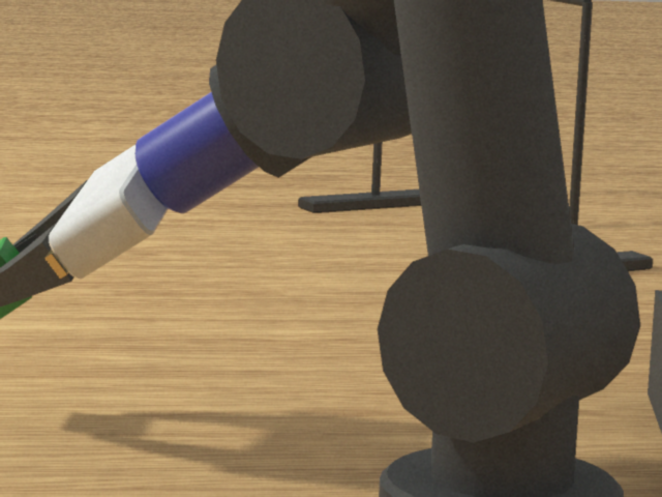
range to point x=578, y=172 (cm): 196
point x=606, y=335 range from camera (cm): 124
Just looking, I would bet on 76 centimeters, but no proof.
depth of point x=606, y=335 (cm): 124
